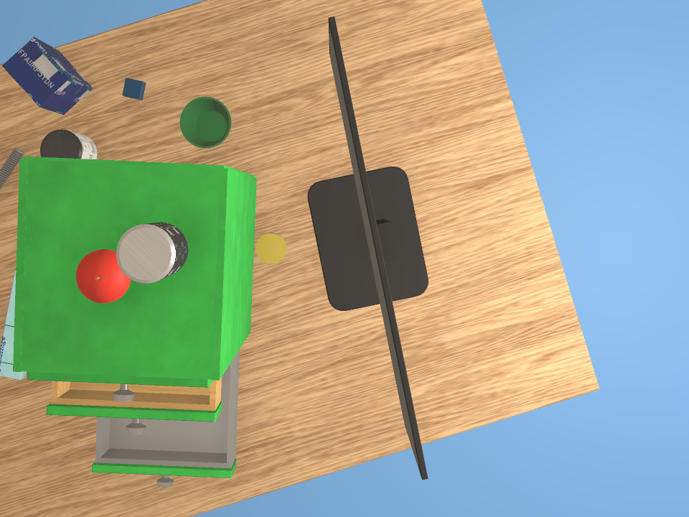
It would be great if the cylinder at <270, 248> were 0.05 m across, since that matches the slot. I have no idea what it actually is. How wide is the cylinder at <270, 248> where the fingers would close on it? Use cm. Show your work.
Distance ~ 192.7 cm
Edge pixels: (260, 237), (282, 258)
Apparent size = sqrt((282 - 260)**2 + (258 - 237)**2) = 30 px
Focal length ~ 1180 px
Actual size = distance * apparent size / focal length = 192.7 * 30 / 1180 = 4.9 cm
